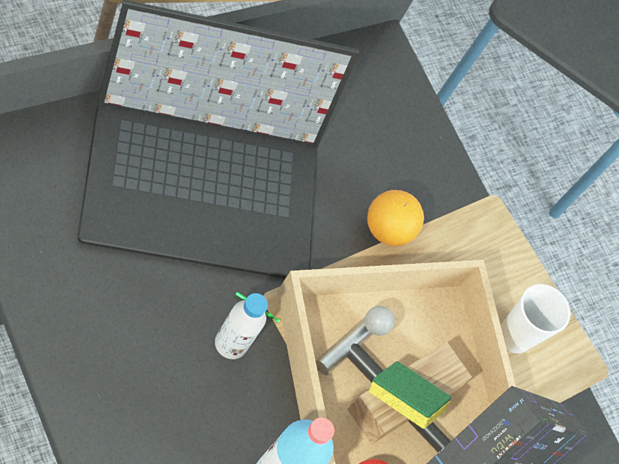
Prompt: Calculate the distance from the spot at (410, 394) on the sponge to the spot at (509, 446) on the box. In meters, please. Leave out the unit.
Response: 0.21

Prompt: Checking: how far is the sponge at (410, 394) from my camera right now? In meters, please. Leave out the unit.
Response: 1.87

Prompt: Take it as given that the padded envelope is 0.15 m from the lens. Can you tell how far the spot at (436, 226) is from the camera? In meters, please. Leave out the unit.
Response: 2.12

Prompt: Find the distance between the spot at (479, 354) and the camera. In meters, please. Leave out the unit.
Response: 2.03

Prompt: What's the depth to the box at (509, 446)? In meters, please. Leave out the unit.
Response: 1.69

